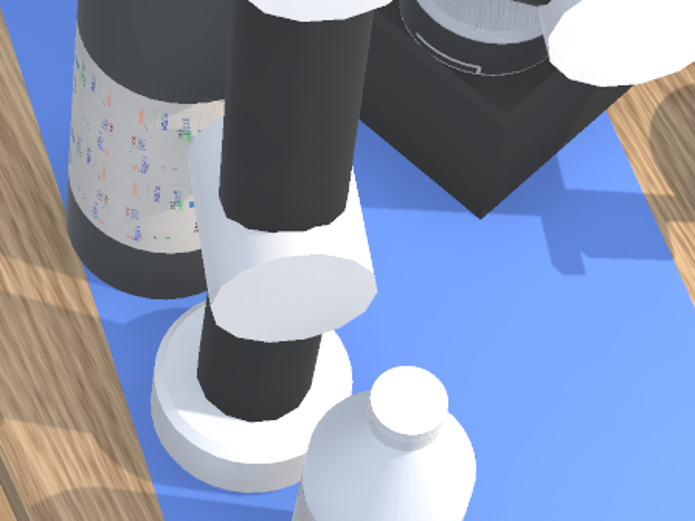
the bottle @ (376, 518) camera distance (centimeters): 104
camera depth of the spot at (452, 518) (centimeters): 105
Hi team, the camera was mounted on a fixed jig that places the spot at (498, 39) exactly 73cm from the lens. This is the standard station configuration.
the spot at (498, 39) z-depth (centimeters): 73
